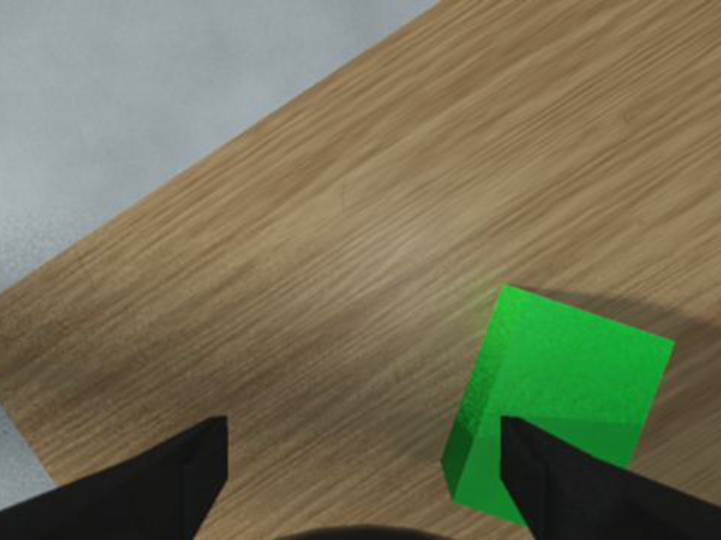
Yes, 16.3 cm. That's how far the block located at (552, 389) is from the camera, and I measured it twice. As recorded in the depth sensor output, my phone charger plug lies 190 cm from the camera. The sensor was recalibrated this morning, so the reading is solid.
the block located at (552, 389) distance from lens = 16.3 cm
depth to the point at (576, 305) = 19.2 cm
